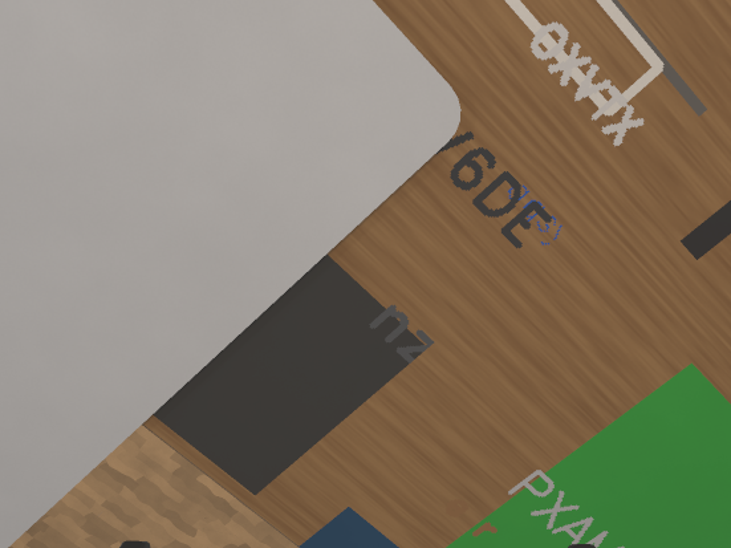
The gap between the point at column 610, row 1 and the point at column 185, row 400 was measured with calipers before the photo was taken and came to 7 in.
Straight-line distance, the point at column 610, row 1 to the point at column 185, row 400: 7 in.
